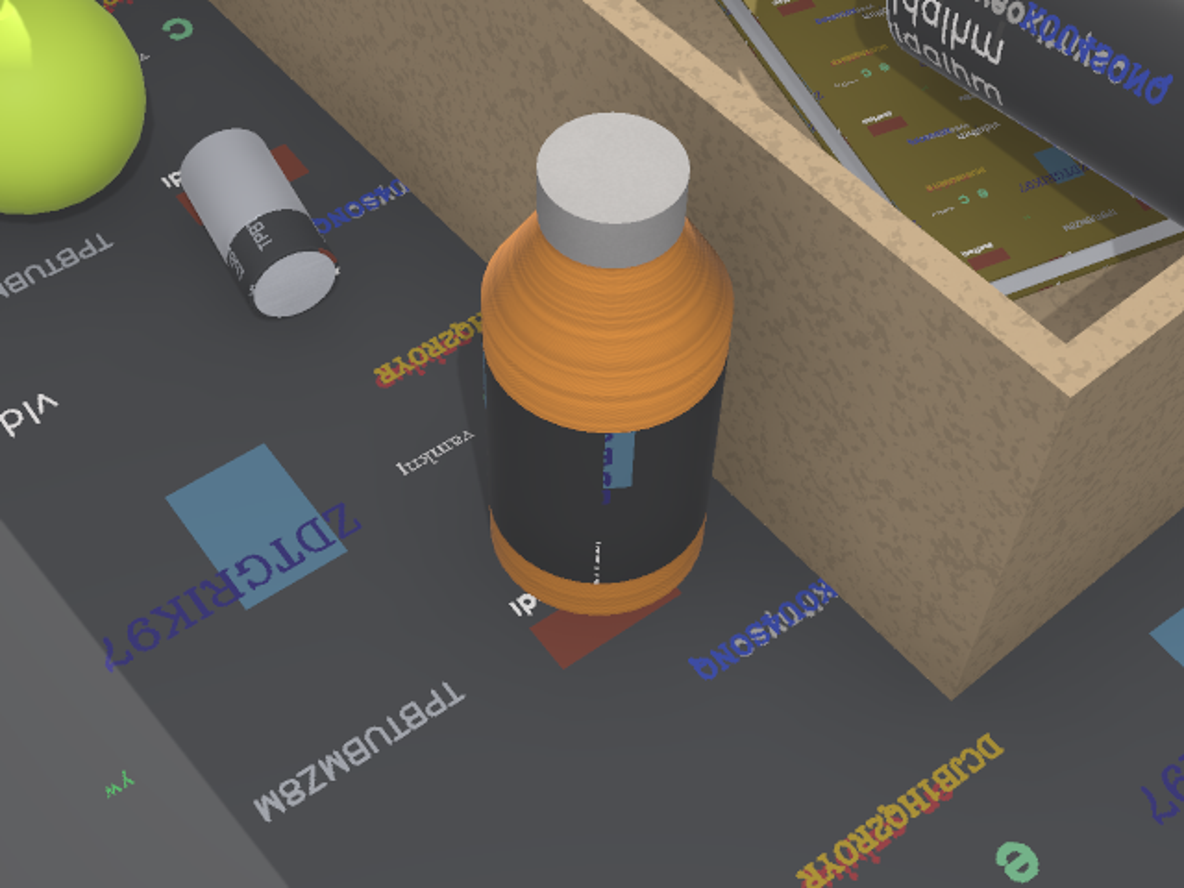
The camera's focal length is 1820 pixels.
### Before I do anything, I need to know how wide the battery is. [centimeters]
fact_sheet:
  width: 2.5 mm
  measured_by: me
Roughly 2.5cm. The 2.5 mm figure must have the wrong number or unit.

